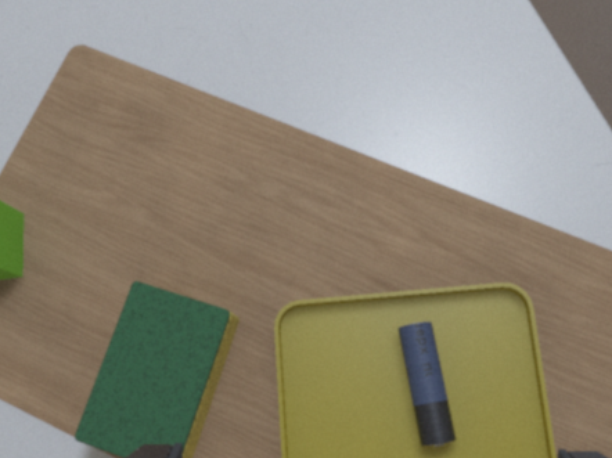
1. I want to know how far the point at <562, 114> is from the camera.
approx. 495 millimeters
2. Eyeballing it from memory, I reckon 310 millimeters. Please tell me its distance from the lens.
approx. 495 millimeters
